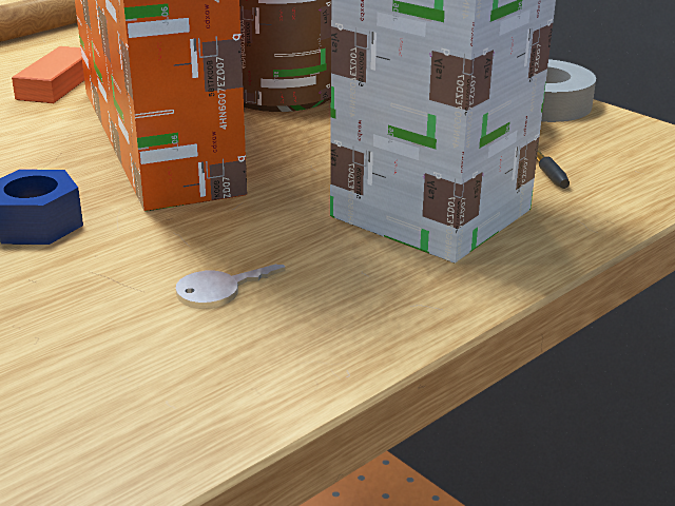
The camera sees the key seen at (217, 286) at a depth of 41.2 cm.
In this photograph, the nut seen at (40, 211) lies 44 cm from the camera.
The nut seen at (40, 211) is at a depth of 44 cm.
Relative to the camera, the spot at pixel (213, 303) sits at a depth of 40.2 cm.
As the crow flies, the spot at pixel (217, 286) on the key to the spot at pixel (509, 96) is 15.1 cm.
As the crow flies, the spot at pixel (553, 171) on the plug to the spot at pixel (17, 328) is 27.8 cm.
